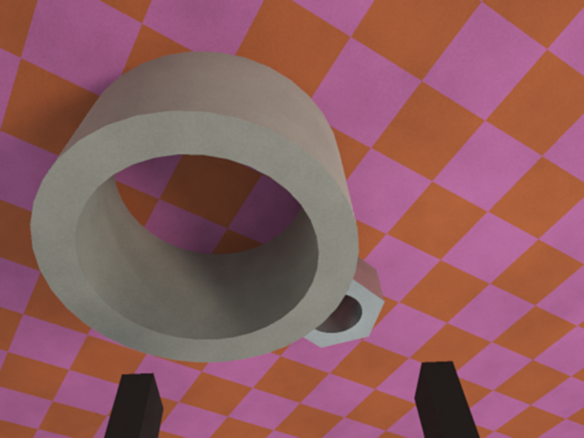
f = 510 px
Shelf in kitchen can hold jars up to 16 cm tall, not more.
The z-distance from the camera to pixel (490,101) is 18.5 cm.
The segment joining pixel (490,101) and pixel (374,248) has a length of 7.7 cm.
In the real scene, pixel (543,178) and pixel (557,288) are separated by 6.7 cm, point to point.
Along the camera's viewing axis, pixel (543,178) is 20.6 cm out.
